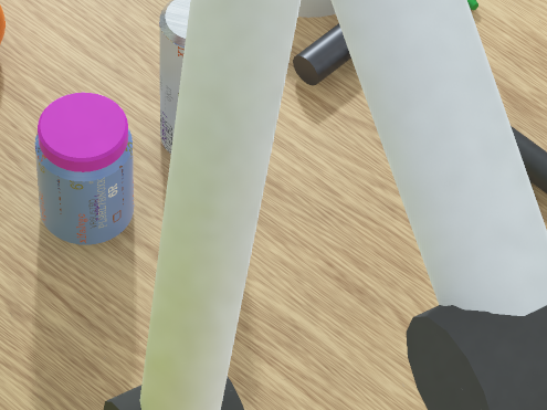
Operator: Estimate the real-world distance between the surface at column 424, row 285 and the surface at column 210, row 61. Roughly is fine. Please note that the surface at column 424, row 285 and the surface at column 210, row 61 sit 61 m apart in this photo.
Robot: It looks closer to 61 centimetres, so I'd double-check that 61 m.
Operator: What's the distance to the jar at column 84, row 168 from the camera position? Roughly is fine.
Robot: 162 centimetres
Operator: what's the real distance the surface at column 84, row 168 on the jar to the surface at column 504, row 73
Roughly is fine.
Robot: 37 centimetres
